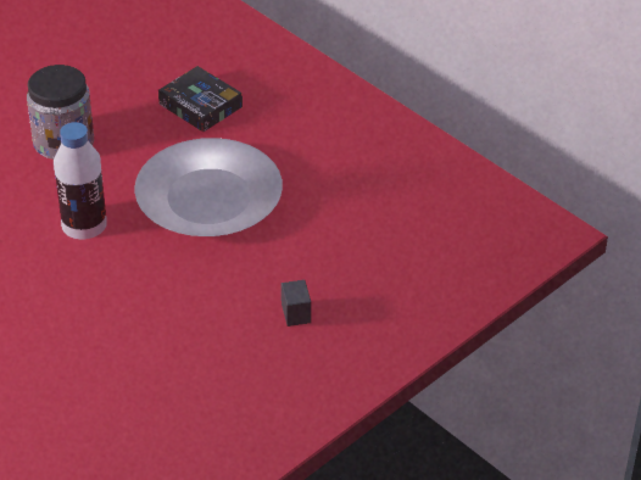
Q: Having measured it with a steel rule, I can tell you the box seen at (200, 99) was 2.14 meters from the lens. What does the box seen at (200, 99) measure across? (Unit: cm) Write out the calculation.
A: Depth = 214.0 cm (your figure)
Edges: (173, 80), (227, 115)
Apparent size = √((227 − 173)² + (115 − 80)²) = 64 px
Focal length ≈ 1700 px
Actual size = depth × apparent size / focal length = 214.0 × 64 / 1700 = 8.1 cm
